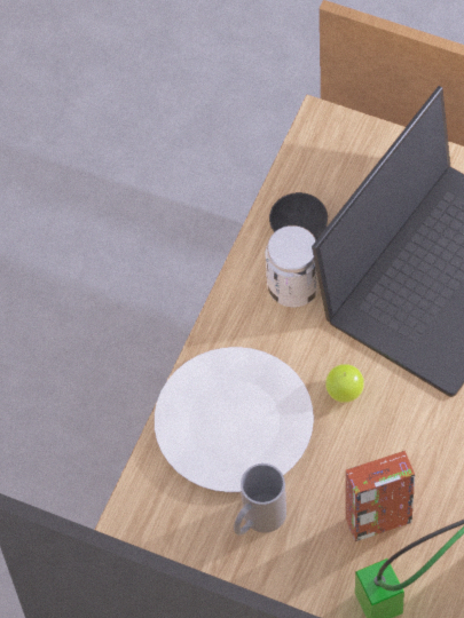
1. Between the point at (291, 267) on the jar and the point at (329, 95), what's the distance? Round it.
0.5 meters
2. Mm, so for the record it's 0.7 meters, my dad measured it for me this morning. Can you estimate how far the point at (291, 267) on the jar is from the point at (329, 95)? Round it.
0.7 meters
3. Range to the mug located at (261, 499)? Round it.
4.4 meters
